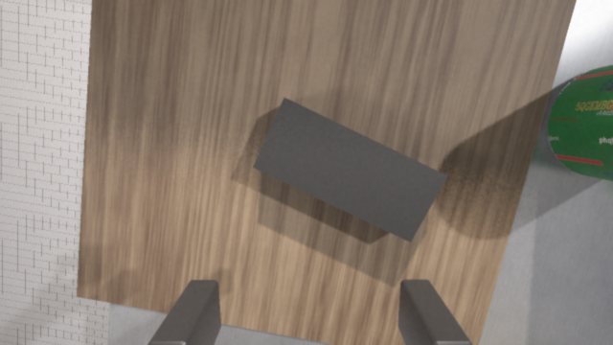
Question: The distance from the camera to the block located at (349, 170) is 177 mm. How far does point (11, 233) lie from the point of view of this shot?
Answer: 1097 mm

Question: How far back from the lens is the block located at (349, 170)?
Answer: 177 mm

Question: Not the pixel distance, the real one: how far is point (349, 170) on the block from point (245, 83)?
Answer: 85 mm

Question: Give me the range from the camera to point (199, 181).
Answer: 210 mm

